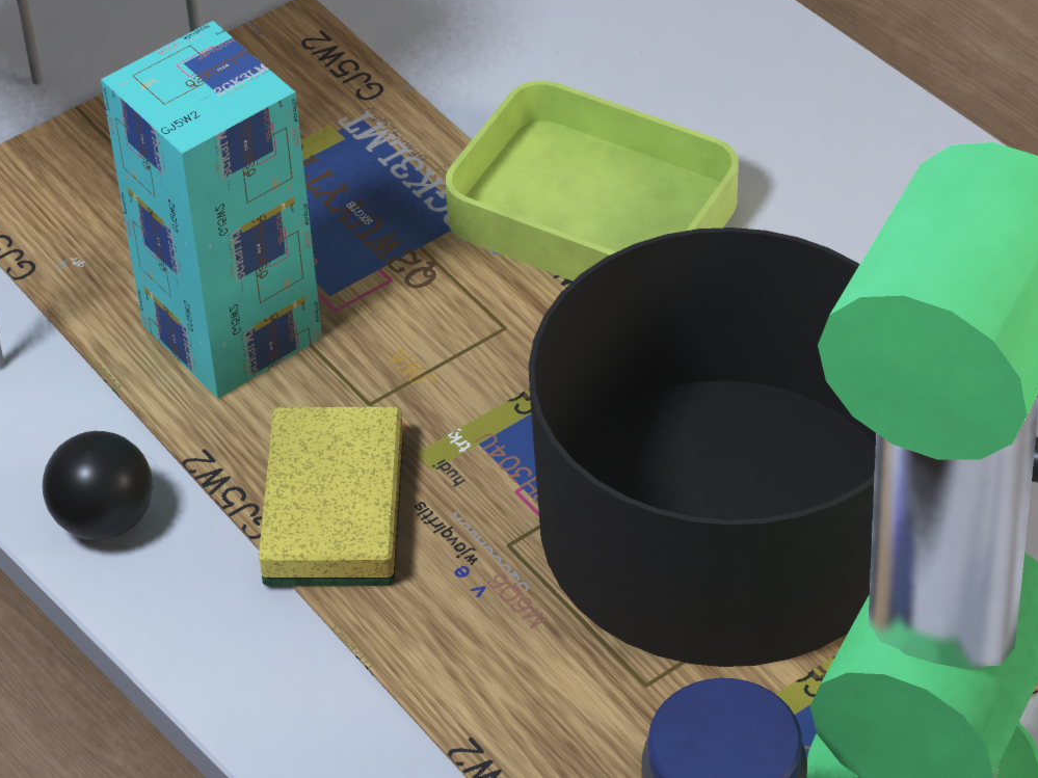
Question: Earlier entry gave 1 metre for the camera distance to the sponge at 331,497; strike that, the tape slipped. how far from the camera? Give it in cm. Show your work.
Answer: True span ≈ 6.9 cm
Endpoints: (265, 492), (398, 500)
Span in the image = √((398 − 265)² + (500 − 492)²) = 133 px
Focal length ≈ 3100 px
Depth = focal length × true span ÷ span in the image = 3100 × 6.9 ÷ 133 = 160.8 cm
